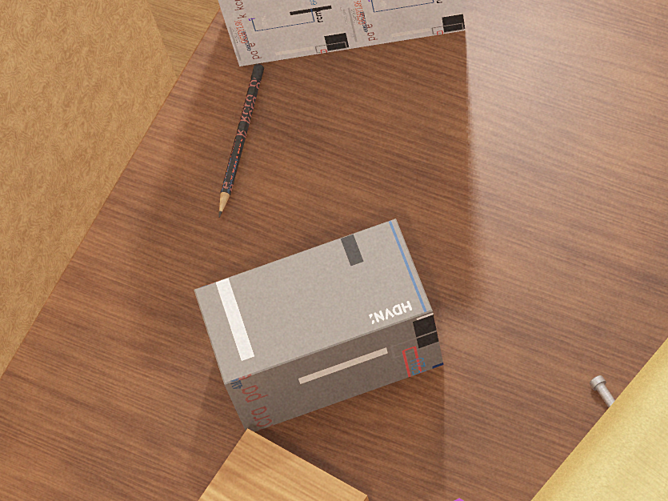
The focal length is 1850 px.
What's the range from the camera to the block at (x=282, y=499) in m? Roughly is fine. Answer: 1.08m
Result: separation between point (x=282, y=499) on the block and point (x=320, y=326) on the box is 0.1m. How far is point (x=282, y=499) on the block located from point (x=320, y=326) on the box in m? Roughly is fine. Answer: 0.1m
